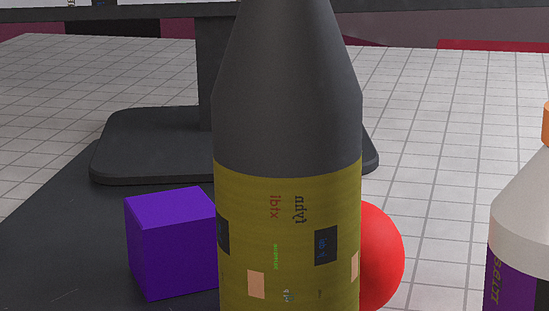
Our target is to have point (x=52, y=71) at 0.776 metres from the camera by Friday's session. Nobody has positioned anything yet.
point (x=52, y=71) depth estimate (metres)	0.938
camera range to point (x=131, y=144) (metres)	0.664
